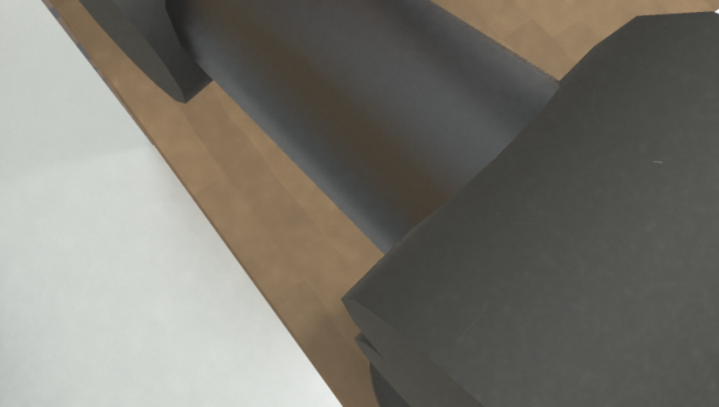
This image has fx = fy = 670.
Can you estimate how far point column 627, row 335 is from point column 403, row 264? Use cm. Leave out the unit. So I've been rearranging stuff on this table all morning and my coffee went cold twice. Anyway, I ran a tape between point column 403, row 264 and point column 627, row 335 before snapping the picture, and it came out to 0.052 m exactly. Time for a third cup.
5.2
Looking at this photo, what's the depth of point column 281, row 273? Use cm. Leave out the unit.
42
